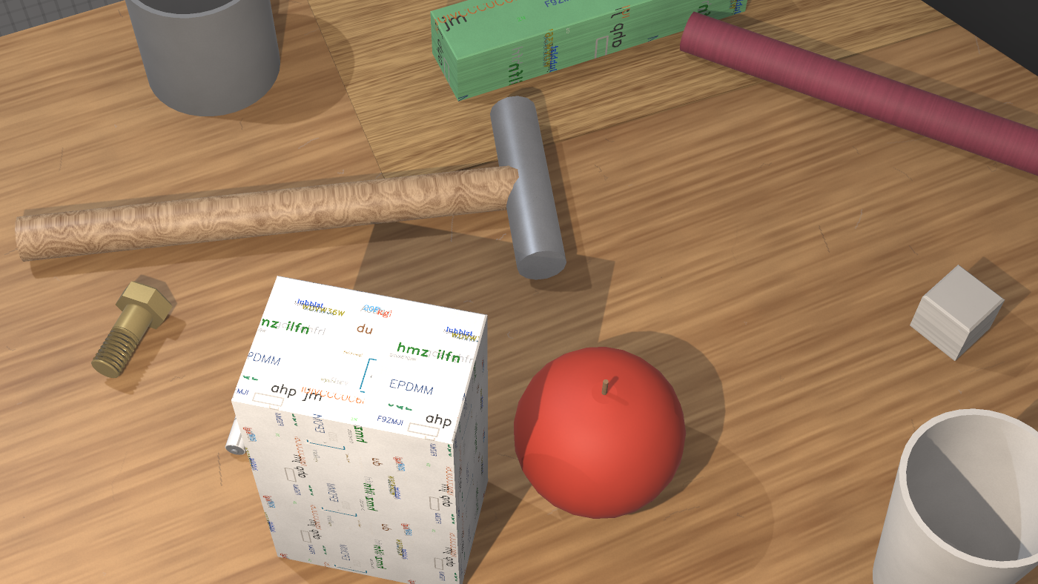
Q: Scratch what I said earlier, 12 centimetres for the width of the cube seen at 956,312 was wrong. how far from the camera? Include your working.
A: Real size ≈ 3.6 cm
Edges: (929, 290), (983, 333)
Size in pixels = √((983 − 929)² + (333 − 290)²) = 69 px
Focal length ≈ 1460 px
Depth = focal length × real size ÷ size in pixels = 1460 × 3.6 ÷ 69 = 76.2 cm
